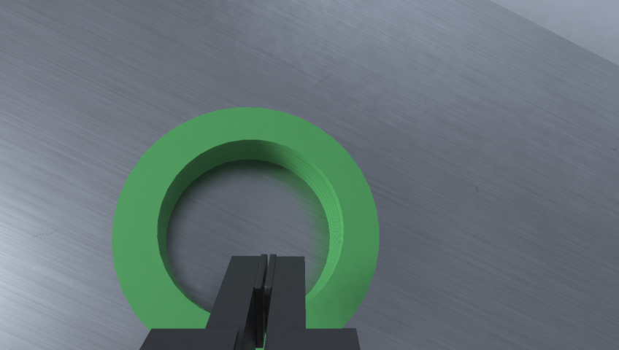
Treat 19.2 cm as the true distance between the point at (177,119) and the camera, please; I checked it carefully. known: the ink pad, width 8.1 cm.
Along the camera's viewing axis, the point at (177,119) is 19.2 cm out.
